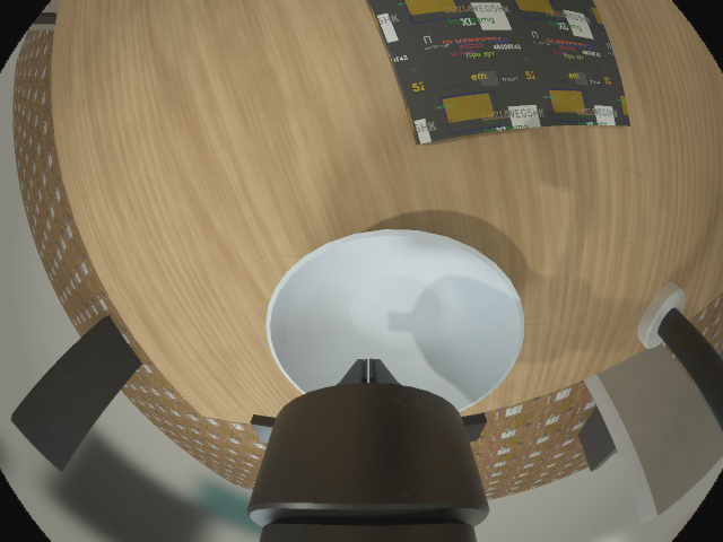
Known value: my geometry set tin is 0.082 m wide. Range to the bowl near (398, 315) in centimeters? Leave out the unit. 19.9
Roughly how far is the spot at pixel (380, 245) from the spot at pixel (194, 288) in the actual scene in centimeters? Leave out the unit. 19.8
